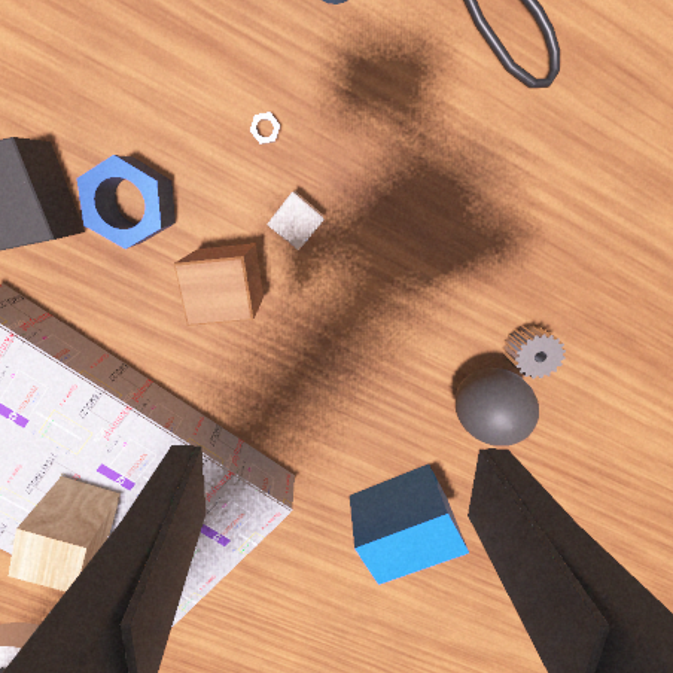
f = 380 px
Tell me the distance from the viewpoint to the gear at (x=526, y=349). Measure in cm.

22.1

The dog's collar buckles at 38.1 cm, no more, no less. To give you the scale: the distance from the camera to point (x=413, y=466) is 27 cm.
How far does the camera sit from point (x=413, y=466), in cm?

27

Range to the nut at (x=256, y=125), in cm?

17.7

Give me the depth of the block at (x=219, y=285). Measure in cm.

17.4

